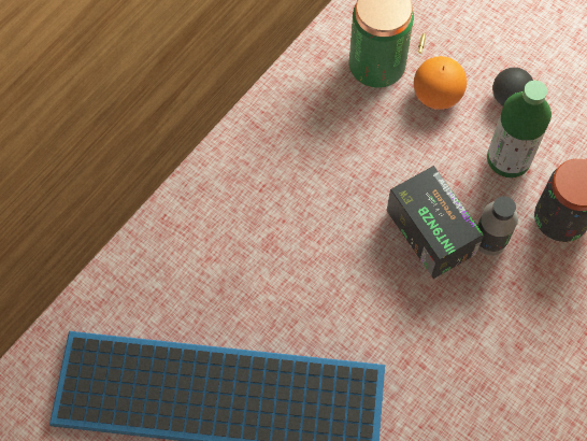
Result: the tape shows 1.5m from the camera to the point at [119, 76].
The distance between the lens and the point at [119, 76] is 1.5m.
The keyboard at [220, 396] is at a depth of 1.19m.
